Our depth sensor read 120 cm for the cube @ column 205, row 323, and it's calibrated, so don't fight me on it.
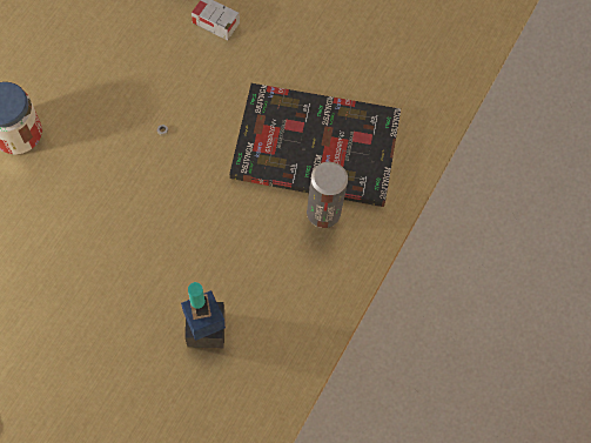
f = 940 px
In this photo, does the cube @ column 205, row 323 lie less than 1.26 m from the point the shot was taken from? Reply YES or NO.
YES

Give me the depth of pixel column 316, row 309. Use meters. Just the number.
1.31

